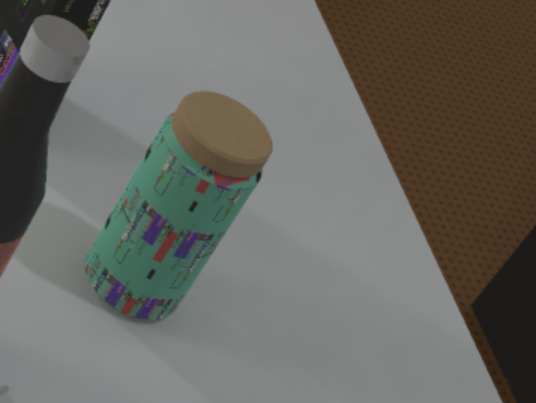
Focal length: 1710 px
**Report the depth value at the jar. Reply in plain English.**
The jar has a depth from the camera of 102.2 cm.

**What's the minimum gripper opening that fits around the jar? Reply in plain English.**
The physical width of the jar comes out to 6.6 cm.

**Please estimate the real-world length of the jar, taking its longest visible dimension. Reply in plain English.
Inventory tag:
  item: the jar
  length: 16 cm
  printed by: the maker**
Along its longest axis, the jar measures 16 cm.

